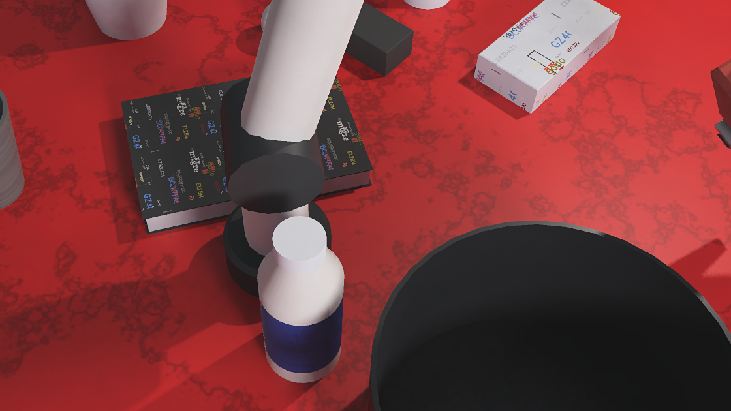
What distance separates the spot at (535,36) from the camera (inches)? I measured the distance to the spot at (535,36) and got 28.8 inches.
28.8 inches, going by the figure you gave.

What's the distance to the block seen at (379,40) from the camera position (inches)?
28.4 inches from the camera.

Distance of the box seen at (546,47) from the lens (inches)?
28.5 inches.

